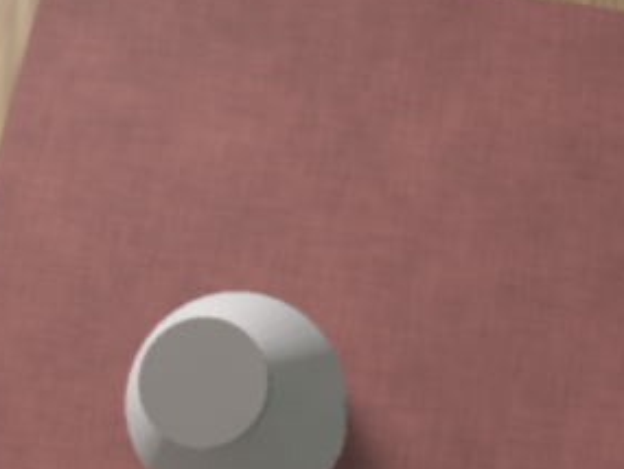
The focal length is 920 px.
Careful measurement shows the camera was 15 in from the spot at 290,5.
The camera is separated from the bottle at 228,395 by 6.9 in.
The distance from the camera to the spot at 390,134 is 14.4 in.
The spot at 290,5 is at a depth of 15 in.
